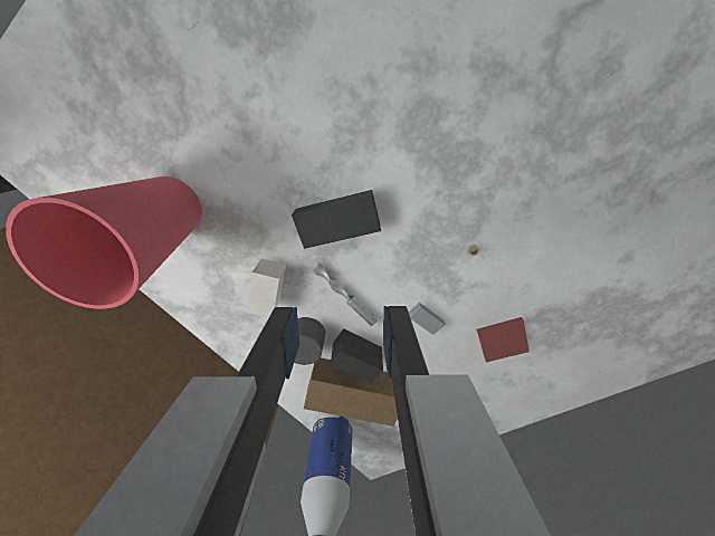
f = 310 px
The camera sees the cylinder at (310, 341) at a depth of 0.33 metres.
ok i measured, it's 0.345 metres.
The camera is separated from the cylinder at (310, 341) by 0.345 metres.
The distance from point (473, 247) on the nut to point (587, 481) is 2.826 metres.
